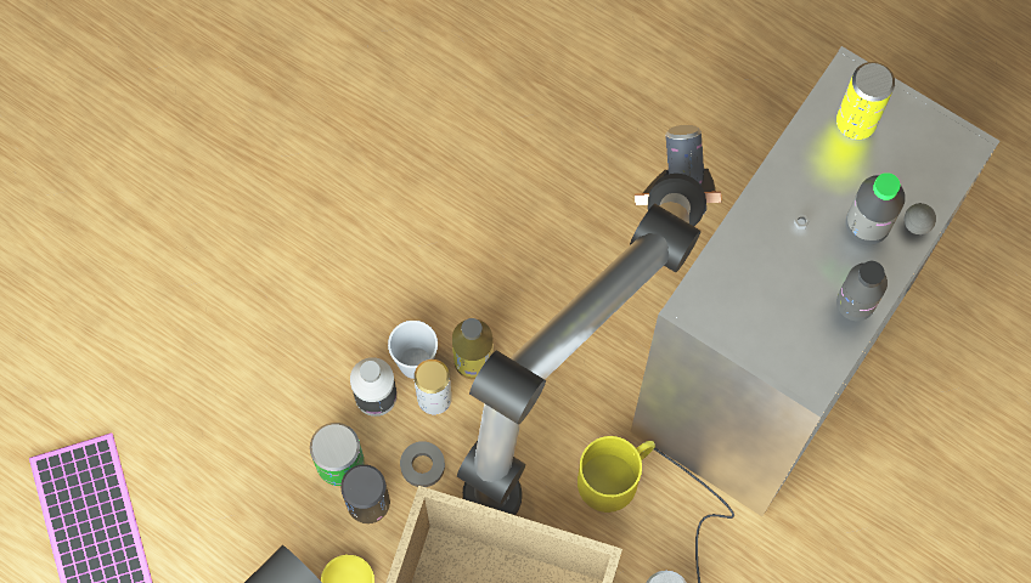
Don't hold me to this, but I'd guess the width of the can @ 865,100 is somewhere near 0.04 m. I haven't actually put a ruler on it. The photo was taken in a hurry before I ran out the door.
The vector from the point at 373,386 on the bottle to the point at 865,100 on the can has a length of 0.91 m.
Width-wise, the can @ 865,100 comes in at 0.05 m.
